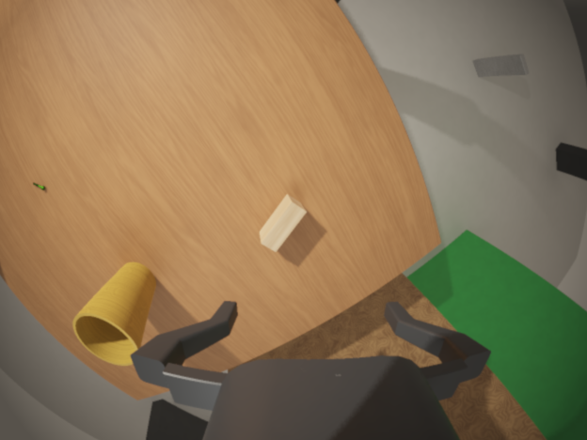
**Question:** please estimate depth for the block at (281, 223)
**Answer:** roughly 23 centimetres

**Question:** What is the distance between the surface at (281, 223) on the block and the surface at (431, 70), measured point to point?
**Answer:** roughly 130.8 centimetres

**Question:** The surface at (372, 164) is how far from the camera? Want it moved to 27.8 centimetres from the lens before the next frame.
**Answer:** roughly 25.4 centimetres

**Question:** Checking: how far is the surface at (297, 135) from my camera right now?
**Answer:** roughly 23 centimetres

